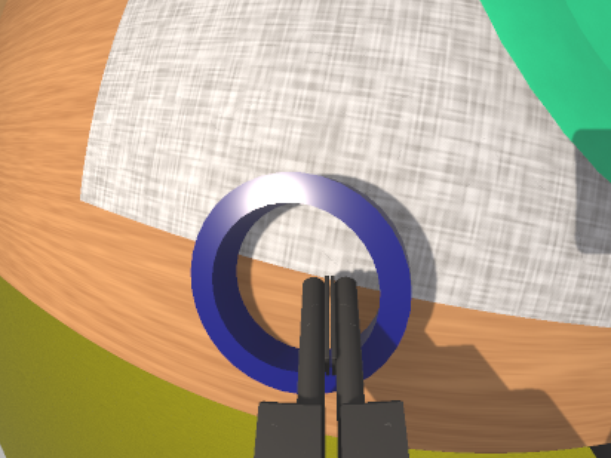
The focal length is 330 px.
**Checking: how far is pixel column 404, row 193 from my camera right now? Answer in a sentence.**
The range from the camera to pixel column 404, row 193 is 145 millimetres.

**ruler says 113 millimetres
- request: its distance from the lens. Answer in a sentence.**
The range from the camera to pixel column 404, row 193 is 113 millimetres.

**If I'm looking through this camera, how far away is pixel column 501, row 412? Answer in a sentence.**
The distance from the camera to pixel column 501, row 412 is 108 millimetres.

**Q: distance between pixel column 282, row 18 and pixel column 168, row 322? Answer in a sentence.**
The vector from pixel column 282, row 18 to pixel column 168, row 322 has a length of 148 millimetres.

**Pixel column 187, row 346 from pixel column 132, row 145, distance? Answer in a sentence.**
The direct distance between pixel column 187, row 346 and pixel column 132, row 145 works out to 101 millimetres.

